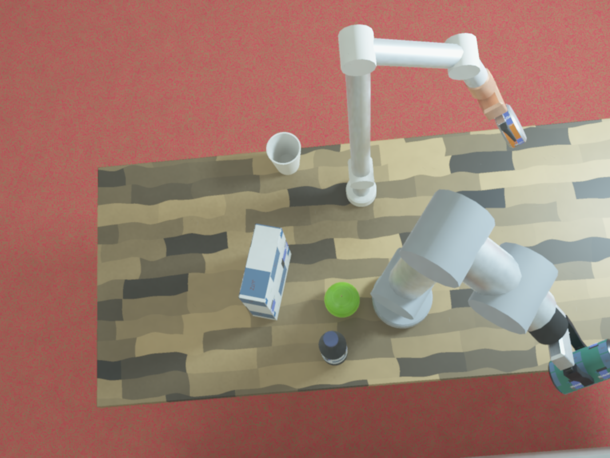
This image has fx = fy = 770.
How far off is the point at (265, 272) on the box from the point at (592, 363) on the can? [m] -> 0.662 metres
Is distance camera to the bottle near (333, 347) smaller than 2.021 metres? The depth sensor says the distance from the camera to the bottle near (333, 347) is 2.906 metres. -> No
